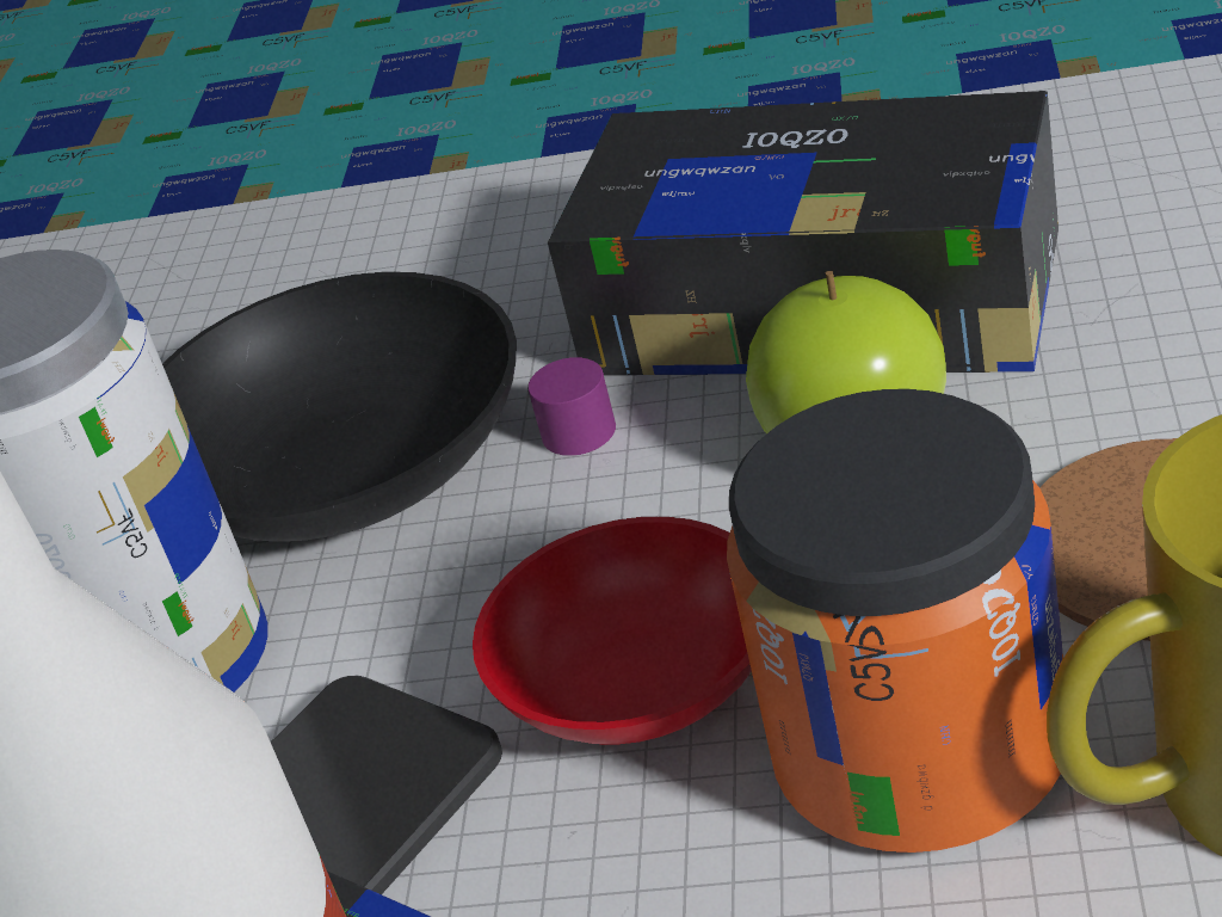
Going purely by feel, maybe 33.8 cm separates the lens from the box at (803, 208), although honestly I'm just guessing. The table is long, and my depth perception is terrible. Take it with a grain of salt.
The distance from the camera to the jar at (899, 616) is 51.8 cm.
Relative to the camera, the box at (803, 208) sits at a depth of 73.5 cm.
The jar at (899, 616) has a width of 8.4 cm.
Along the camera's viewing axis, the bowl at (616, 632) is 66.5 cm out.
